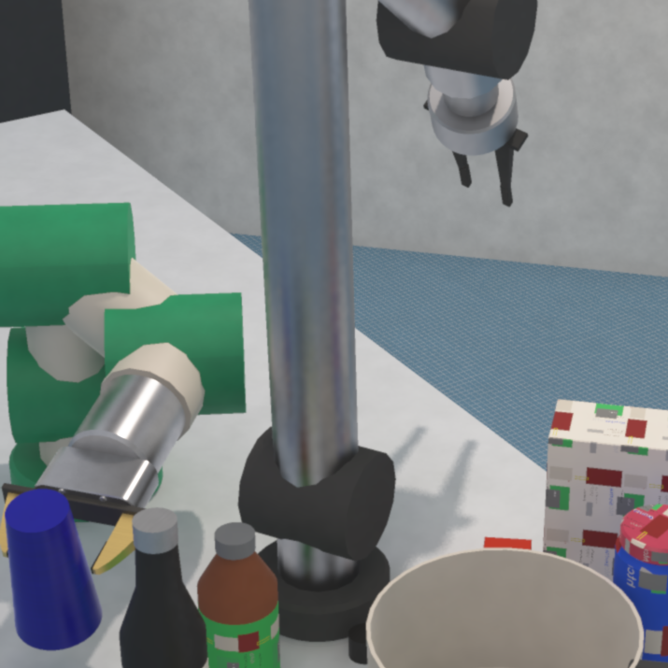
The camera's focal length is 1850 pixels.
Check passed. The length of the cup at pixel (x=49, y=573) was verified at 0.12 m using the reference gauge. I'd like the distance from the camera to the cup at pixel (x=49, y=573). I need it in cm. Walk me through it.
Physical span ~ 12.0 cm (given)
Endpoints: (20, 494), (67, 648)
Apparent span = sqrt((67 - 20)**2 + (648 - 494)**2) = 161 px
Depth = focal length * physical span / apparent span = 1850 * 12.0 / 161 = 137.9 cm
